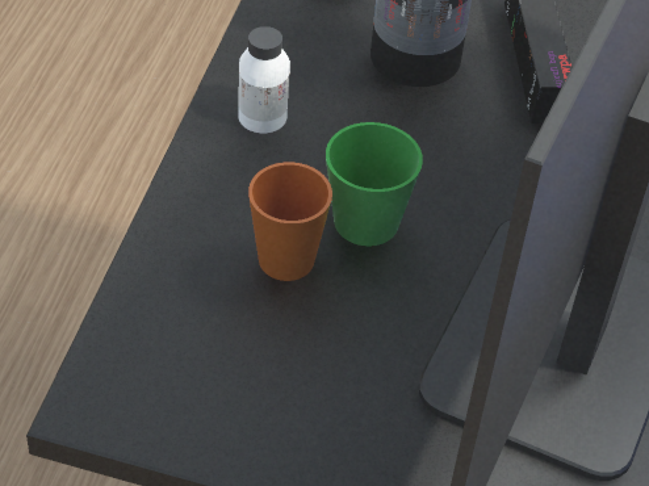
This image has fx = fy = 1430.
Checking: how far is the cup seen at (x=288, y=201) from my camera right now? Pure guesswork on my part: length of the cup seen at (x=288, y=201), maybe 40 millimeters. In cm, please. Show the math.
True size ~ 9.5 cm
Endpoints: (285, 163), (303, 276)
Size in the image = sqrt((303 - 285)**2 + (276 - 163)**2) = 114 px
Distance from the camera = focal length * true size / size in the image = 1430 * 9.5 / 114 = 119.2 cm
